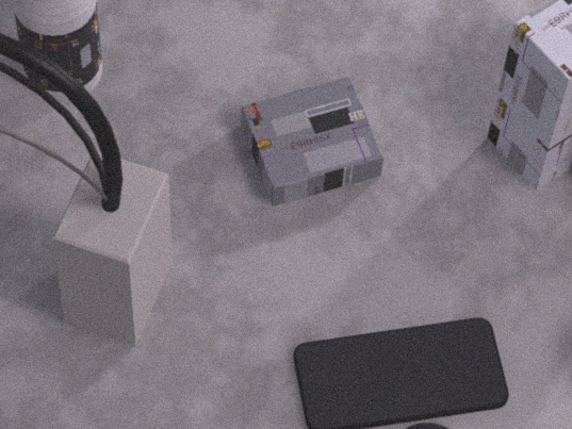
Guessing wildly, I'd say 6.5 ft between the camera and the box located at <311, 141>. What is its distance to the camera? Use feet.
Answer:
4.9
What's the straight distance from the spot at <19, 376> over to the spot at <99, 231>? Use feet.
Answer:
0.5
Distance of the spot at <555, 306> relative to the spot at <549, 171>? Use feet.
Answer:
0.4
